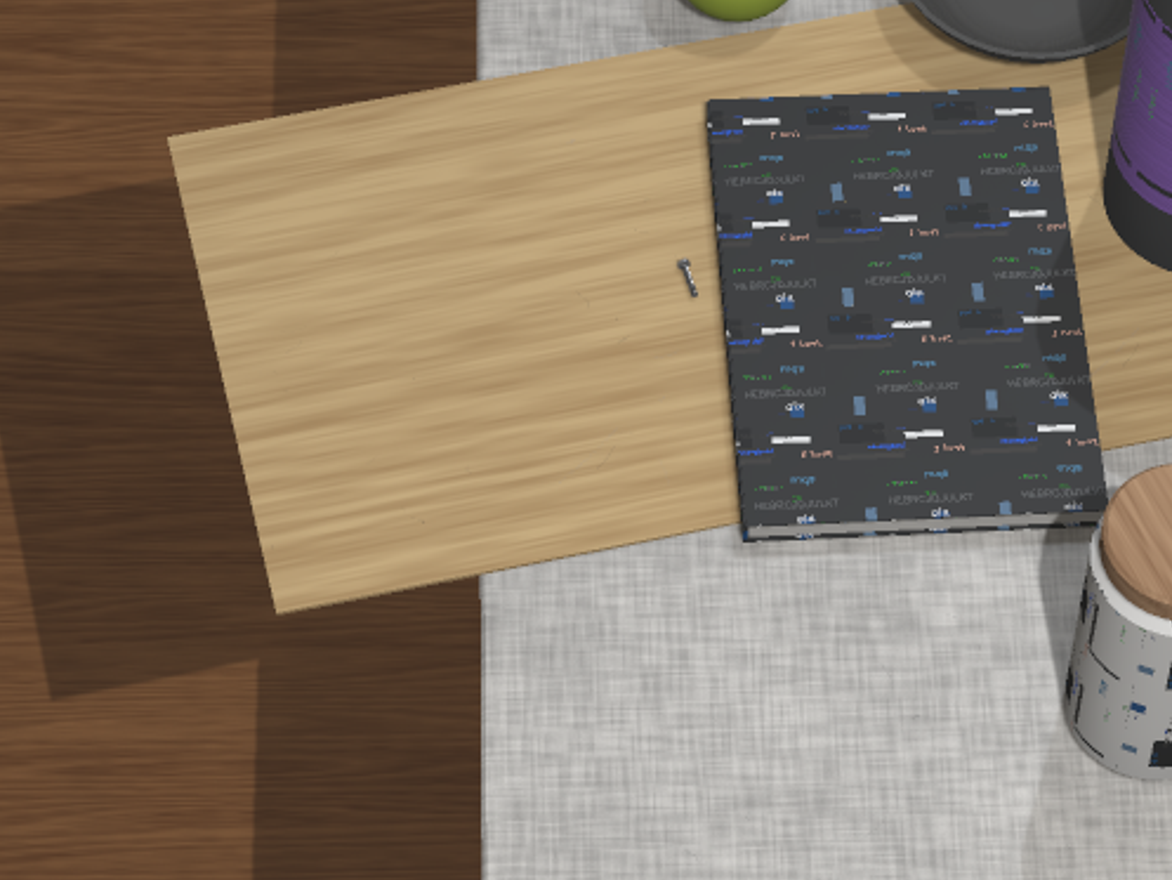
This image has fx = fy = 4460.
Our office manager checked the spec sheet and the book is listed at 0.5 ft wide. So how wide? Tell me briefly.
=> For the book, the width is 0.5 ft.
